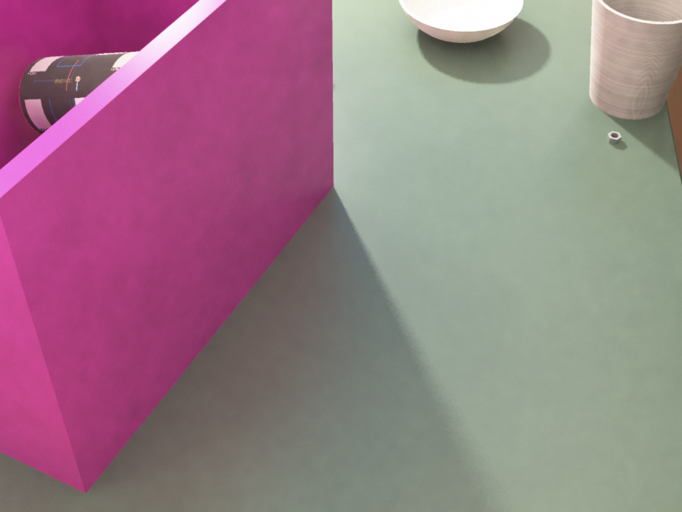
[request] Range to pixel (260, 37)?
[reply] 60.5 centimetres
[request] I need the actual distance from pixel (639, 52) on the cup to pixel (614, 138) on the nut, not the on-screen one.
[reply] 6.8 centimetres
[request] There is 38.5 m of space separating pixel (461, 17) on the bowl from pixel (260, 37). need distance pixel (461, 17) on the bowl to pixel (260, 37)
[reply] I think there's been a mix-up: it looks like 38.5 centimetres, not 38.5 m.
